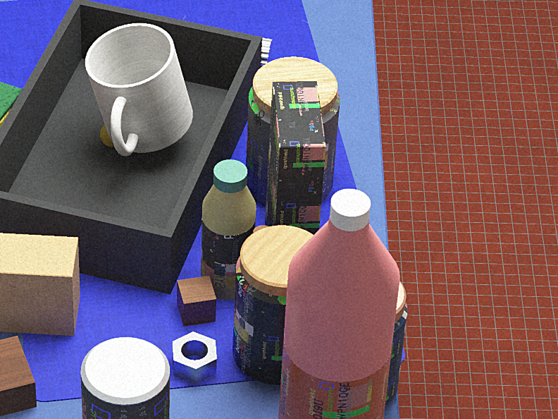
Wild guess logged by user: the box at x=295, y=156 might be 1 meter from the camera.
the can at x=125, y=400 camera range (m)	1.7
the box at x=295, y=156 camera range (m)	1.8
